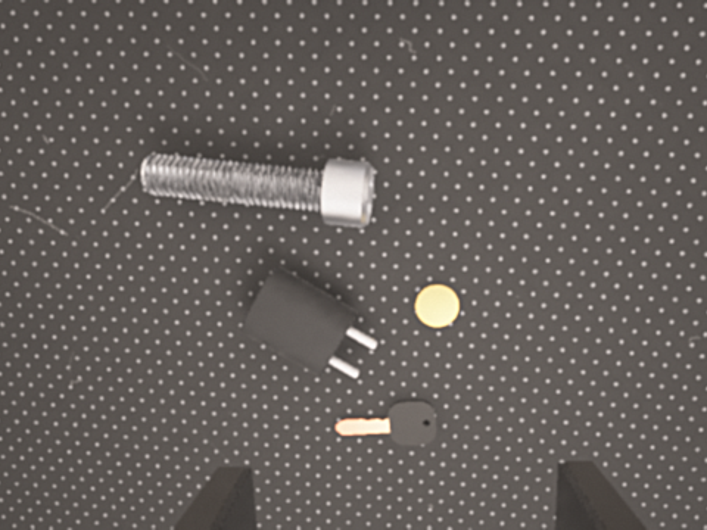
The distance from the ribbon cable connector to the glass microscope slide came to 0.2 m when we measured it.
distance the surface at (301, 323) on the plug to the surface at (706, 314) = 0.21 m
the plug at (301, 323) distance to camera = 0.22 m
